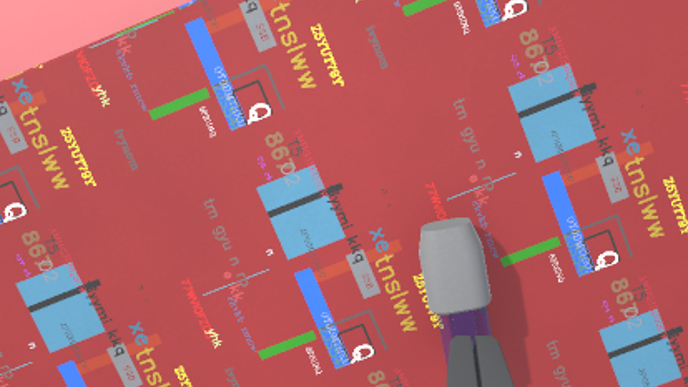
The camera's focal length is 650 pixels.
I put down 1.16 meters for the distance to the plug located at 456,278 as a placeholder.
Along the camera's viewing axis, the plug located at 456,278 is 0.15 meters out.
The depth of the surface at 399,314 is 0.16 meters.
